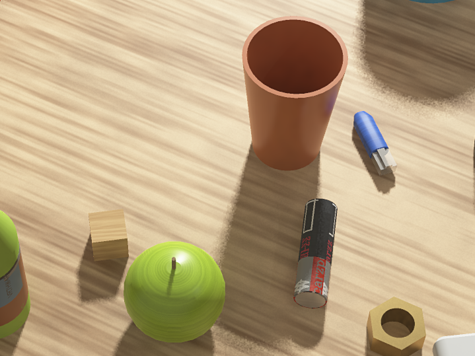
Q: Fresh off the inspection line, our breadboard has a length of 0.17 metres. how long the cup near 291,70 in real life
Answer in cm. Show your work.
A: Distance from the camera ≈ 88.9 cm
Edges: (261, 160), (307, 18)
Span in pixels = √((307 − 261)² + (160 − 18)²) = 149 px
Focal length ≈ 1370 px
Physical span = distance from the camera × span in pixels ÷ focal length = 88.9 × 149 ÷ 1370 = 9.7 cm
